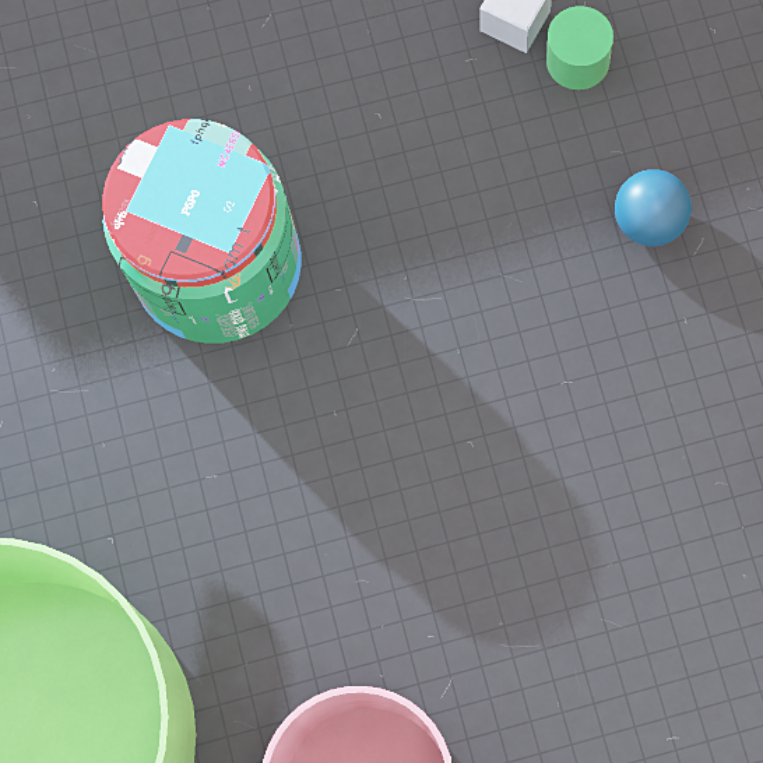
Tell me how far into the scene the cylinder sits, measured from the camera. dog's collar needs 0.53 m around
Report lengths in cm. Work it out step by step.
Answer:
Physical size ~ 3.3 cm
Endpoints: (548, 45), (611, 50)
Apparent size = sqrt((611 - 548)**2 + (50 - 45)**2) = 63 px
Focal length ~ 1830 px
Distance from the camera = focal length * physical size / apparent size = 1830 * 3.3 / 63 = 95.9 cm
